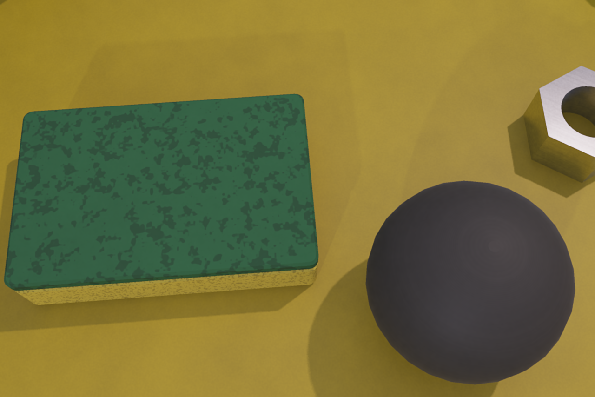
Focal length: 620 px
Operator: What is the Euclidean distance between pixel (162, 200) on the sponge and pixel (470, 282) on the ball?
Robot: 11.4 centimeters
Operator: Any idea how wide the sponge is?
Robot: 7.5 centimeters
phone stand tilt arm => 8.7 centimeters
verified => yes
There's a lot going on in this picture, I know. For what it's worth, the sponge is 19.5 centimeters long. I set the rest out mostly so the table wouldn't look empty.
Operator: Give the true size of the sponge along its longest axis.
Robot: 19.5 centimeters
